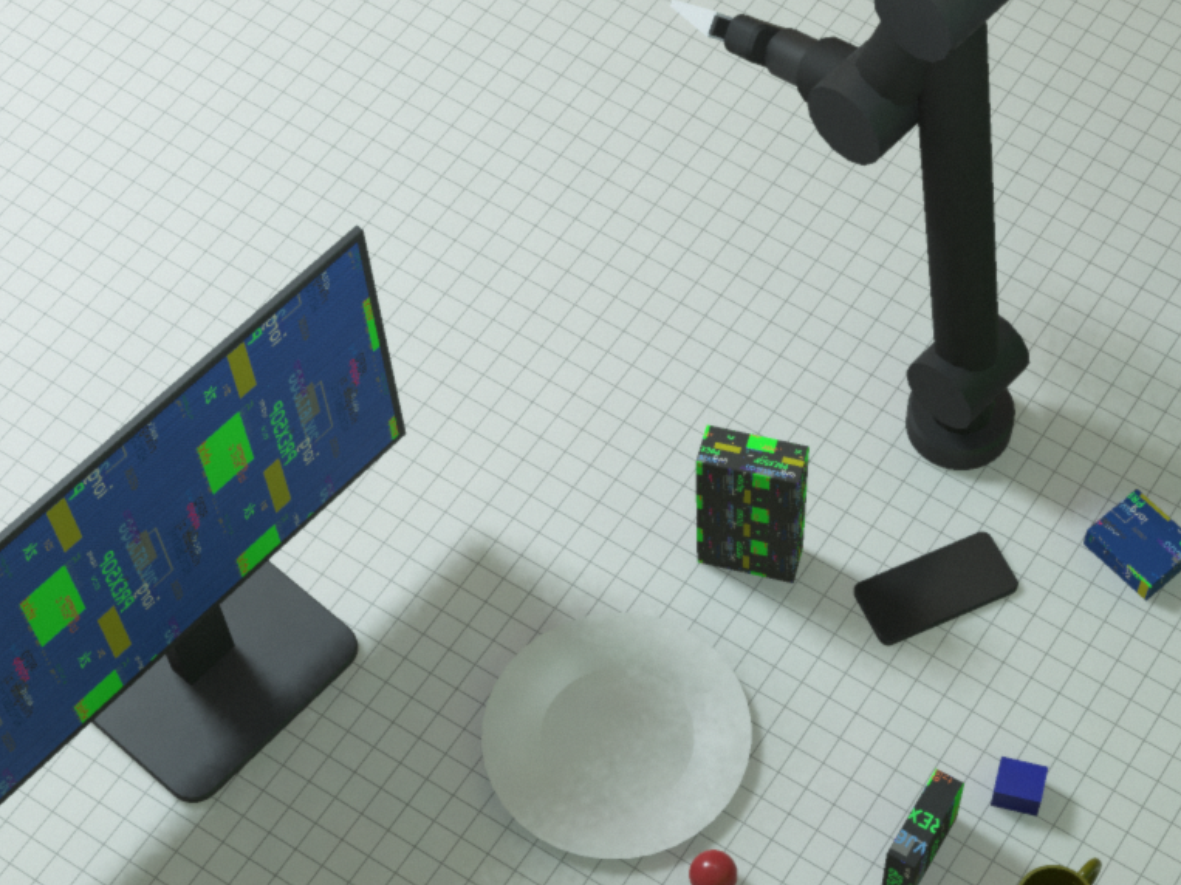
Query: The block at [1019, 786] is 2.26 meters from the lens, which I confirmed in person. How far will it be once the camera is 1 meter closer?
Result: 1.26 meters
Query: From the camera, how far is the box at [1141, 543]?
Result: 2.39 meters
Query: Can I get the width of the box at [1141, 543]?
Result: 0.09 meters
